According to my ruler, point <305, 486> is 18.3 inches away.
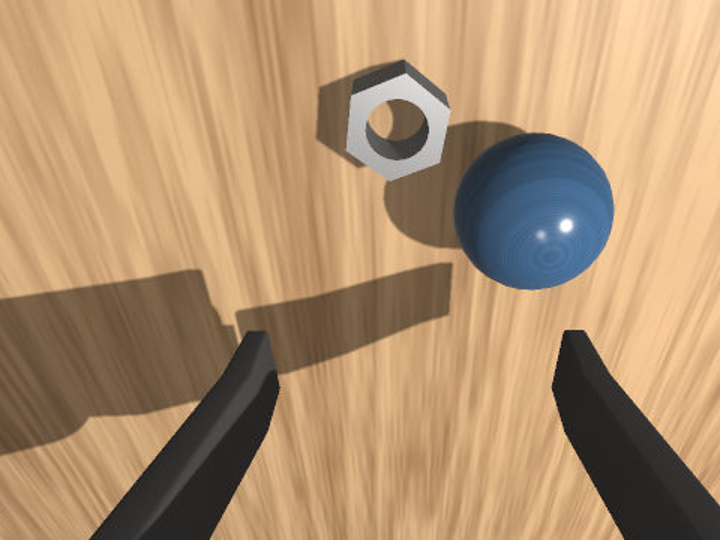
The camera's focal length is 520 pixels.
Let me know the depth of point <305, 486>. 18.3 inches
